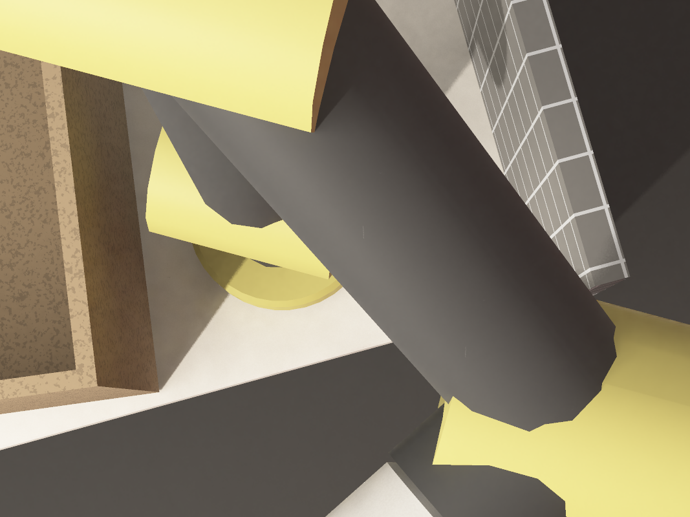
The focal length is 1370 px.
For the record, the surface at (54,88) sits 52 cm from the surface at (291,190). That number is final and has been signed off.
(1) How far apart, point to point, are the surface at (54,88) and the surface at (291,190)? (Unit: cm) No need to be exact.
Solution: 52 cm
